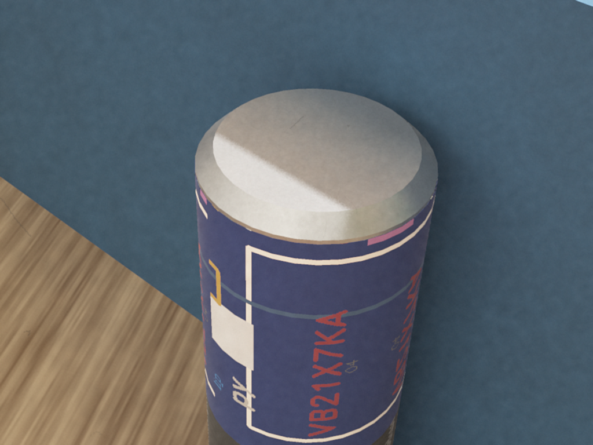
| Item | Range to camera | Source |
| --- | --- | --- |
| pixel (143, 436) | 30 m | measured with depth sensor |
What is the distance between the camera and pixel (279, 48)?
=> roughly 23.4 cm
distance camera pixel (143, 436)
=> About 29.6 cm, going by the photo. Is 30 m a typo?
